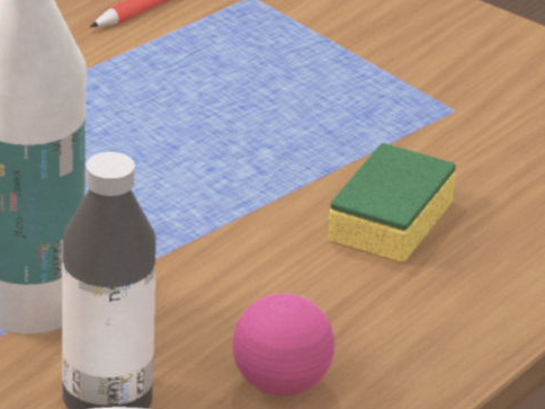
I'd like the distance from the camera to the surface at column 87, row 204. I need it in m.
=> 1.97 metres
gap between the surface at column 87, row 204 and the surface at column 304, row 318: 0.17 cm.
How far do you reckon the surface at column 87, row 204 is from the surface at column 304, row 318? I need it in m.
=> Roughly 0.17 metres. The 0.17 cm figure must have the wrong number or unit.
